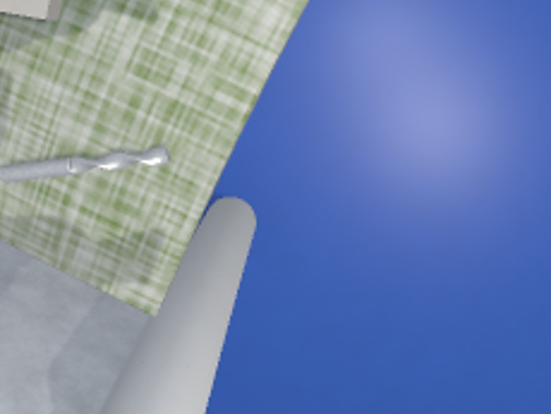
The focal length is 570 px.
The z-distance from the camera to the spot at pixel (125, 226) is 37 centimetres.
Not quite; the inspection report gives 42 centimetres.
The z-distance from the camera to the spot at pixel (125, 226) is 42 centimetres.
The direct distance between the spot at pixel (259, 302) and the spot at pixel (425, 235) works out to 38 centimetres.
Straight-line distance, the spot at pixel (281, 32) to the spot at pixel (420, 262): 88 centimetres.
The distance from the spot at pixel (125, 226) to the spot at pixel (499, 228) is 93 centimetres.
